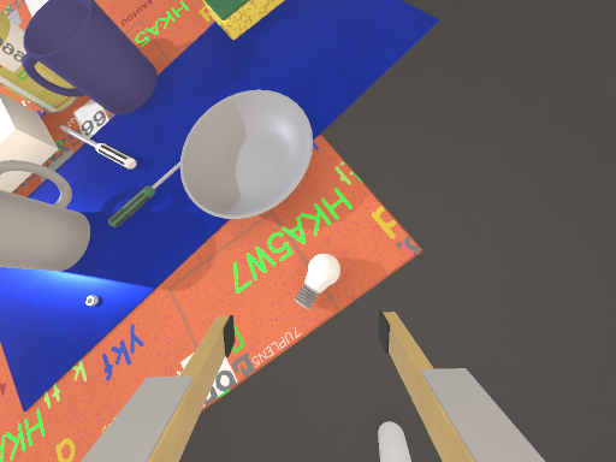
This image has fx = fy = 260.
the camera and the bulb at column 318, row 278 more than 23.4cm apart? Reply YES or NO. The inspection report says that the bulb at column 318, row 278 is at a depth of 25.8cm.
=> YES
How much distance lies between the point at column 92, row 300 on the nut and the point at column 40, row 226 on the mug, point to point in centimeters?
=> 10.8cm
